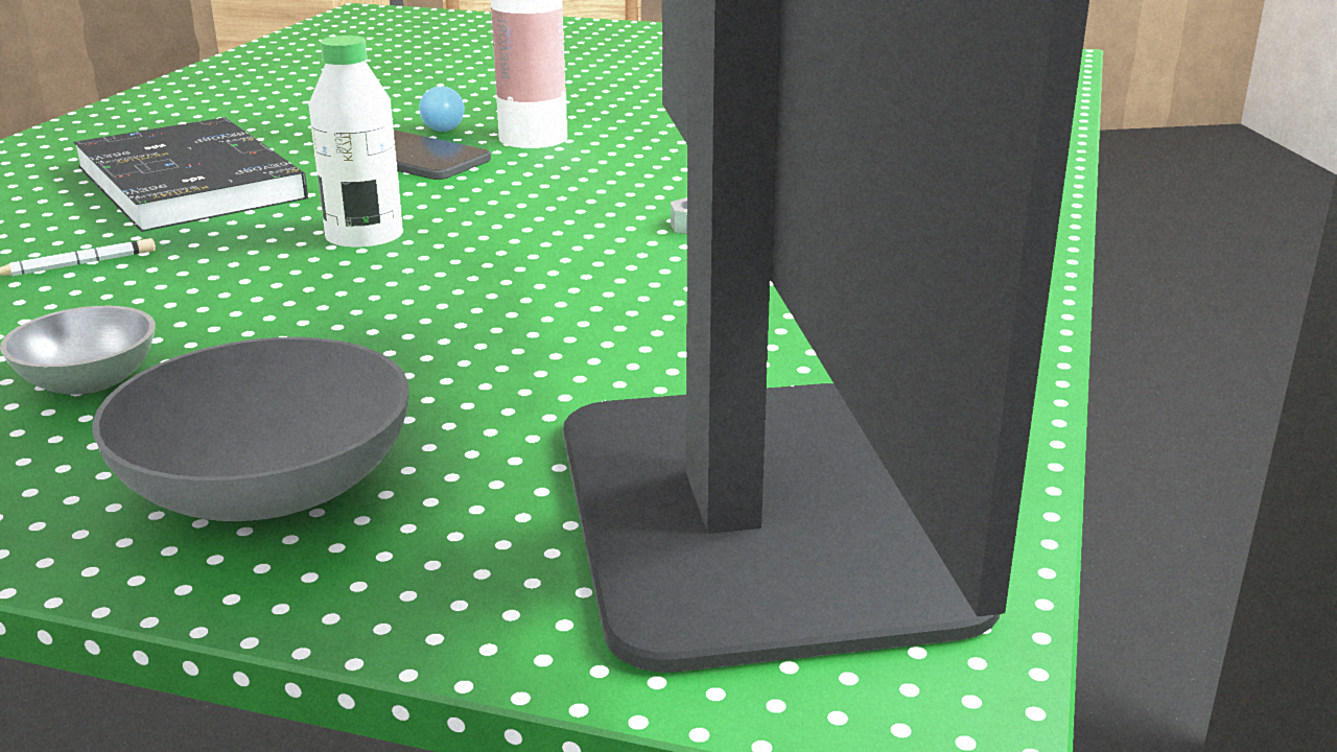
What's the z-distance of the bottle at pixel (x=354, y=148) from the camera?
The depth of the bottle at pixel (x=354, y=148) is 92 cm.
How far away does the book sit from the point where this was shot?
The z-distance from the camera to the book is 103 cm.
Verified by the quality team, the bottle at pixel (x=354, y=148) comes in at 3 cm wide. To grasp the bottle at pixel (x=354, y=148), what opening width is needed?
The width across the bottle at pixel (x=354, y=148) works out to 3 cm.
